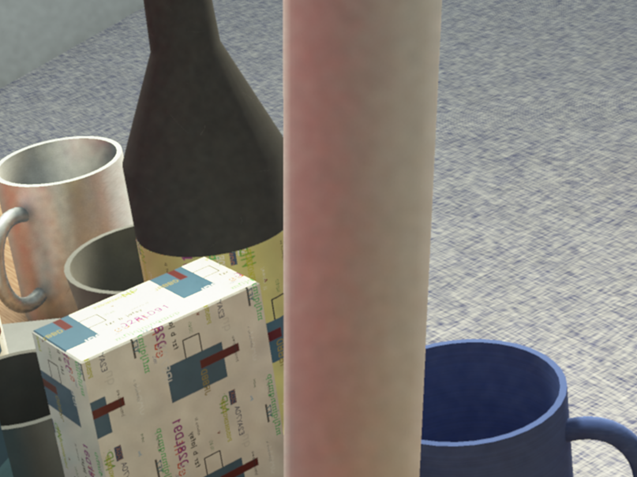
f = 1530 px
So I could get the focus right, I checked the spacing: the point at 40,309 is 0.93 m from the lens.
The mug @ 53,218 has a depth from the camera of 0.897 m.
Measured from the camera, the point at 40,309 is 0.93 m away.
